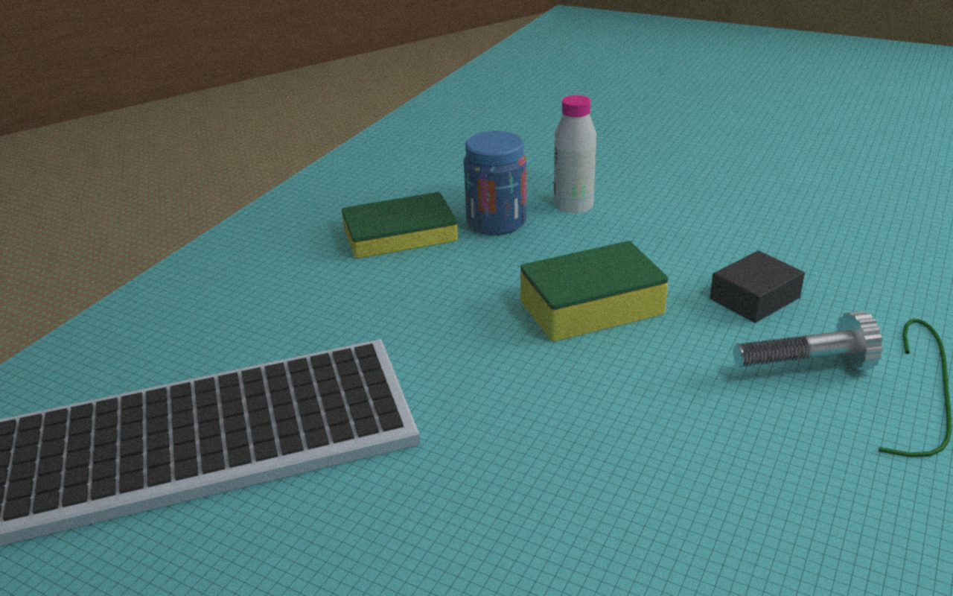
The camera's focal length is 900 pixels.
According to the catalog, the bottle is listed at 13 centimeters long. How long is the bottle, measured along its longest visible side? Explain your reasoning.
True size = 13.0 cm (as stated)
There's nothing to calculate: the length is 13.0 cm.
